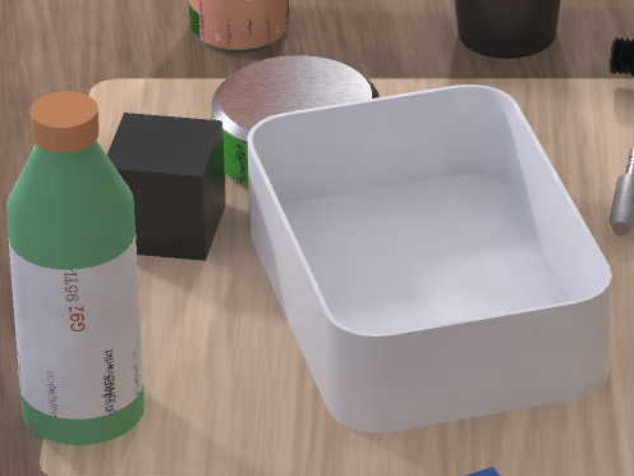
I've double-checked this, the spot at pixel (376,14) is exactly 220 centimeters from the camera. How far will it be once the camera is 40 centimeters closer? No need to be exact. That comes to 180 centimeters.
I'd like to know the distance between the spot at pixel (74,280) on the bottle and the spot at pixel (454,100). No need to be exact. It comes to 28 centimeters.
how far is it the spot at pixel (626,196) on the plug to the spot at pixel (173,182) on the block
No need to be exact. 23 centimeters
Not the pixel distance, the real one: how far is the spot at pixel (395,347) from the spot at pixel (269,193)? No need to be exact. It comes to 13 centimeters.
